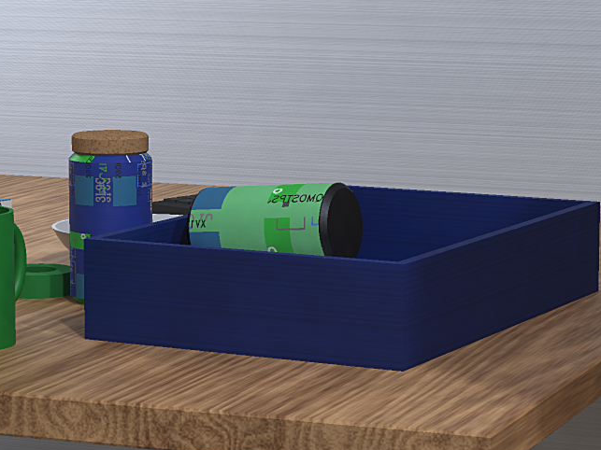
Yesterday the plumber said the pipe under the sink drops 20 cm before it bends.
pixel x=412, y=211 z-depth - 206 cm
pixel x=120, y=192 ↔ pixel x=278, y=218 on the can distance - 16 cm
